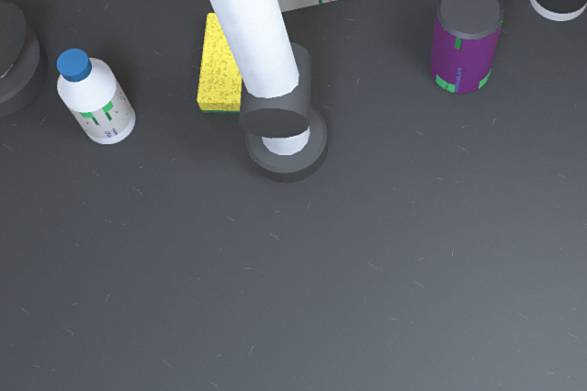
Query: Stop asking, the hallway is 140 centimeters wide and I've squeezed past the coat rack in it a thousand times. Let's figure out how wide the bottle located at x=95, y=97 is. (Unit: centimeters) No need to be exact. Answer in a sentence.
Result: Measured across, the bottle located at x=95, y=97 comes to 5 centimeters.
